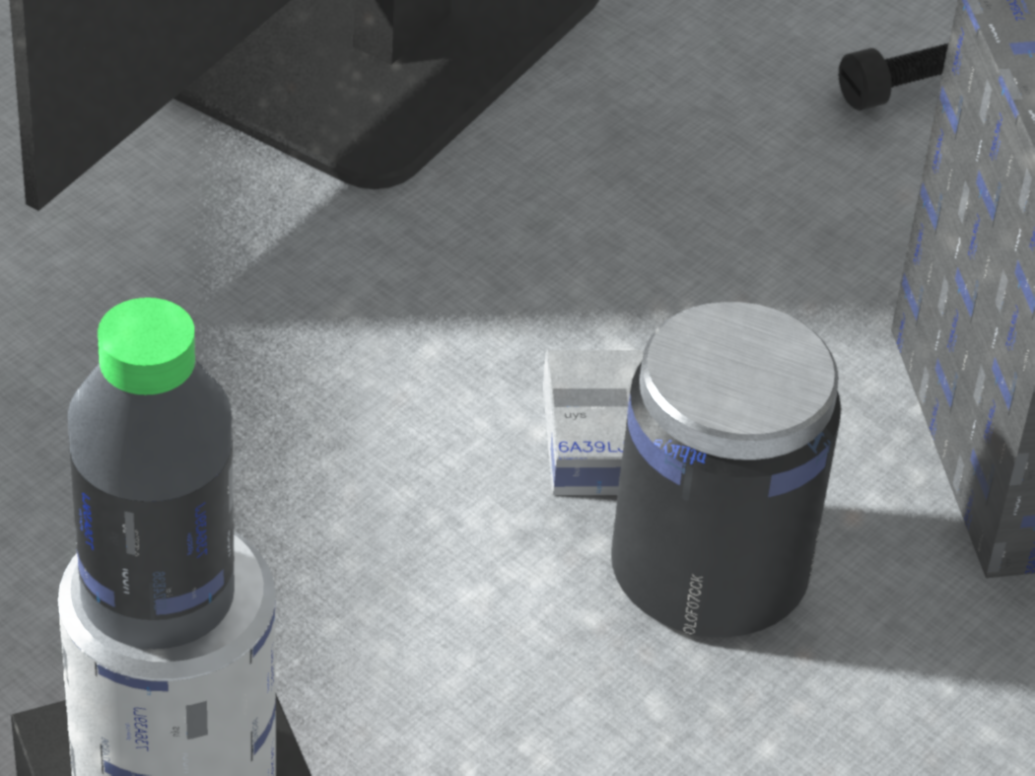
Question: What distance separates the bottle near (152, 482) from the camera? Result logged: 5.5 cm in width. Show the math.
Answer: Physical span = 5.5 cm (from the question)
Opposite edges: (71, 475), (232, 471)
Span in the image = √((232 - 71)² + (475 - 471)²) = 161 px
Focal length ≈ 3030 px
Distance = focal length · physical span / span in the image = 3030 · 5.5 / 161 = 103.5 cm
